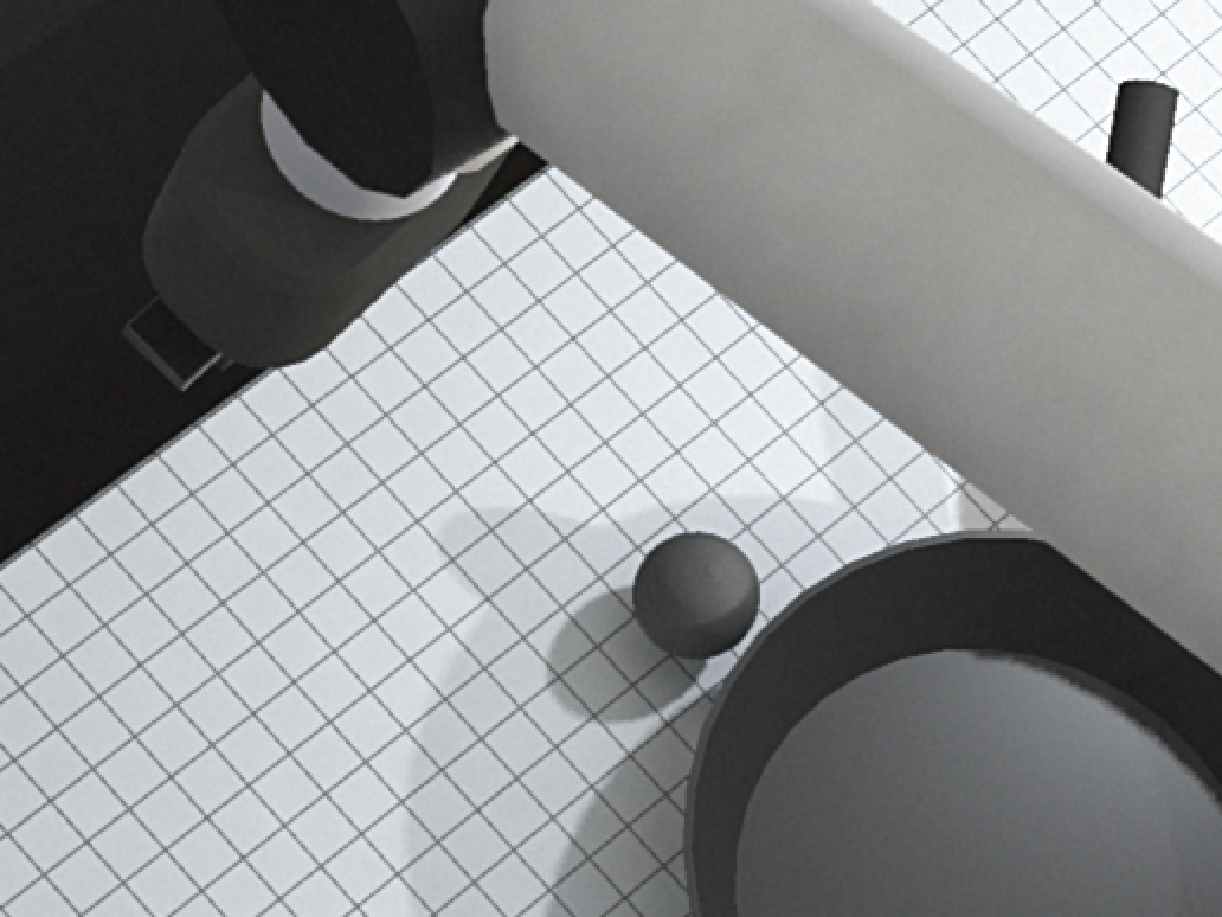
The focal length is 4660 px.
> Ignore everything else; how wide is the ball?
About 0.04 meters.
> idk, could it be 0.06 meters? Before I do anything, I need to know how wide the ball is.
About 0.04 meters.
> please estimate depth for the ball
About 1.53 meters.
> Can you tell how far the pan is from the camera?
About 1.56 meters.
